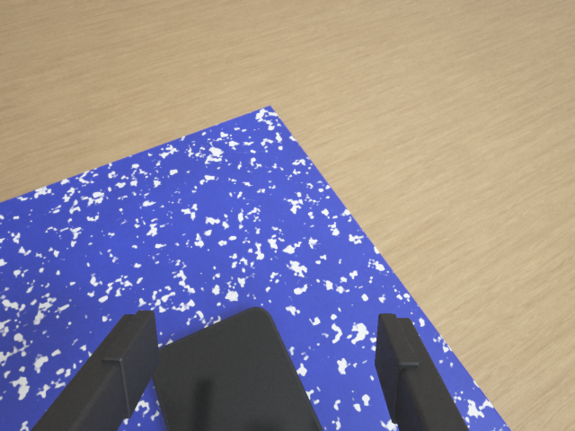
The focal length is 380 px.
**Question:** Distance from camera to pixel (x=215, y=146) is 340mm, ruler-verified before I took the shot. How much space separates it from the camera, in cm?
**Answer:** 34 centimetres

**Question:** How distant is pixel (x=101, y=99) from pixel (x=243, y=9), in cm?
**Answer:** 98.7 centimetres

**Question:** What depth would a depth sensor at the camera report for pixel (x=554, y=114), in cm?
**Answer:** 187.6 centimetres

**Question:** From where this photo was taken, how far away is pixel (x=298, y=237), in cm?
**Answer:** 29.8 centimetres

